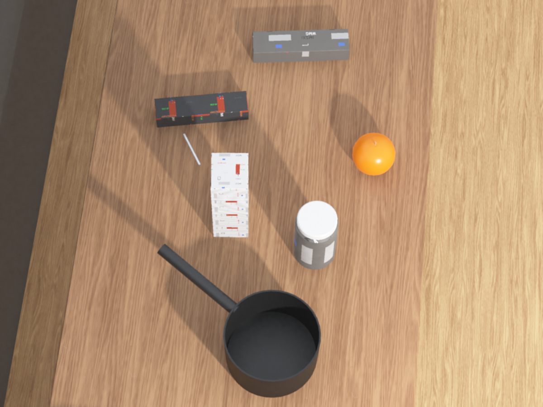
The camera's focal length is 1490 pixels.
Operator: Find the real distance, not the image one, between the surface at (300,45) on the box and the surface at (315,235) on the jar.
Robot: 0.47 m
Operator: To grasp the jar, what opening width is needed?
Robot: 0.07 m
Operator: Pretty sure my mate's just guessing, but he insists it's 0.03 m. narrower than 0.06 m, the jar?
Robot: no
